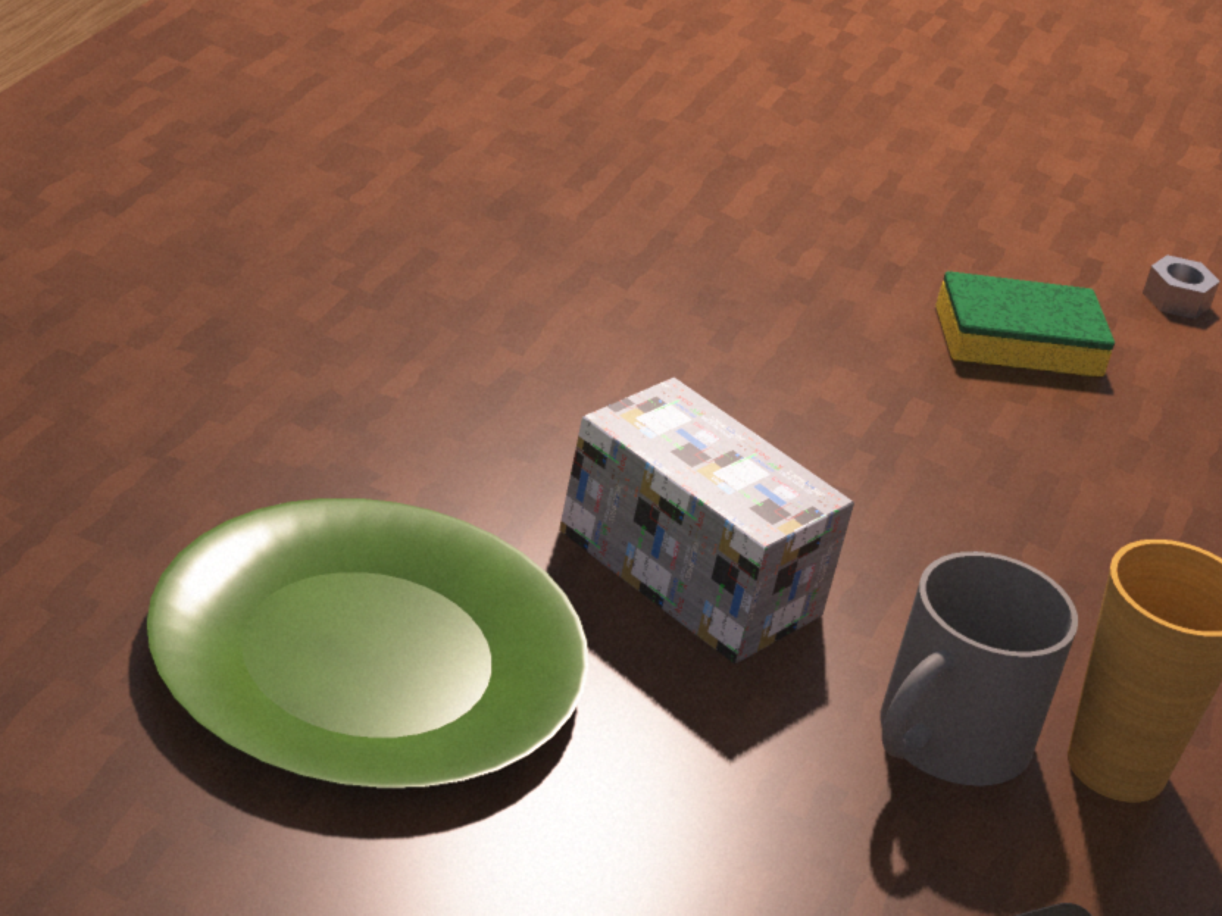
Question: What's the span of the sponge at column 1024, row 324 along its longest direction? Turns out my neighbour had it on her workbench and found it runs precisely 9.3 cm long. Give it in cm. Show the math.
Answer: True size ≈ 9.3 cm (your figure)
No estimate is needed, so the answer is 9.3 cm.
